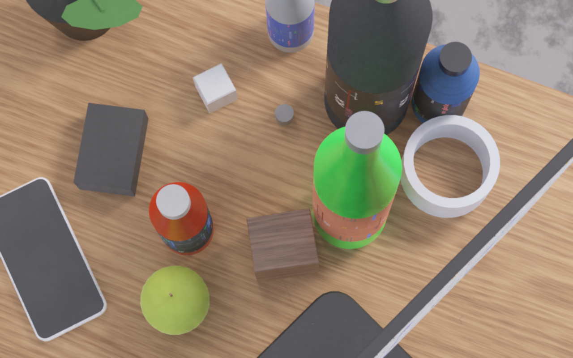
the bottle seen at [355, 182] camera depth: 938mm
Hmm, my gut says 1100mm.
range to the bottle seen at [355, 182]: 938mm
